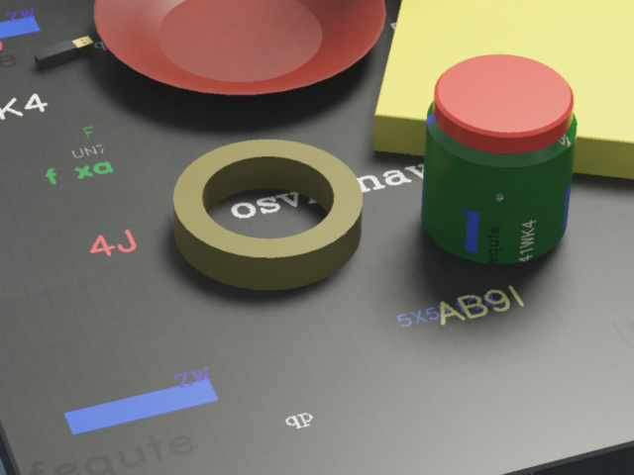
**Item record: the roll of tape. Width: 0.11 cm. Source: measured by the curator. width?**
That 0.11 cm doesn't fit this picture. I'd estimate 0.11 m.

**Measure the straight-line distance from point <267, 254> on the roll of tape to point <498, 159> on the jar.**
Estimated: 0.14 m.

